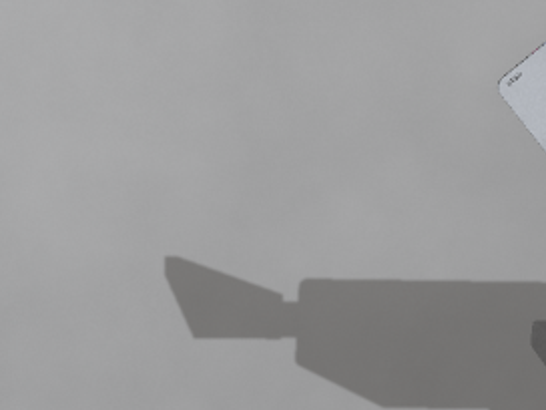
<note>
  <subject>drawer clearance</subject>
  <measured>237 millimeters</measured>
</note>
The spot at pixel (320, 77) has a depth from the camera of 220 millimeters.
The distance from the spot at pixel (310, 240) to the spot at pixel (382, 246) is 21 millimeters.
